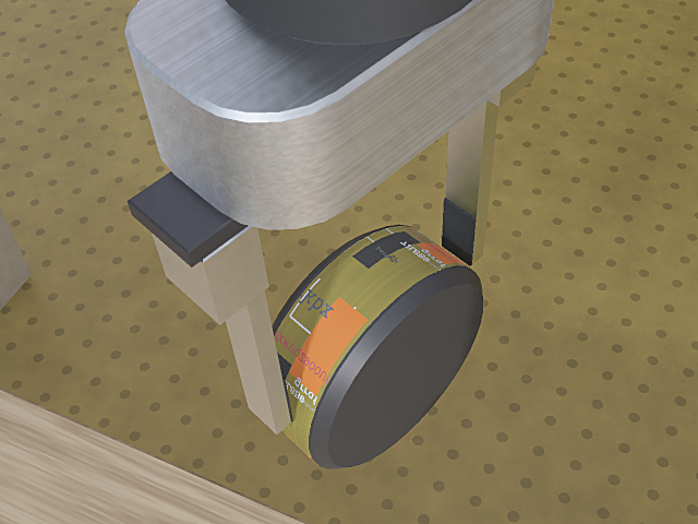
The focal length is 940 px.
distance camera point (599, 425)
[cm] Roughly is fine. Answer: 130 centimetres
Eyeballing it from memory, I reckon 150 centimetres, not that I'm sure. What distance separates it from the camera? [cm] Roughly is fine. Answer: 130 centimetres
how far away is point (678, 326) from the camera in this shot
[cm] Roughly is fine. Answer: 141 centimetres
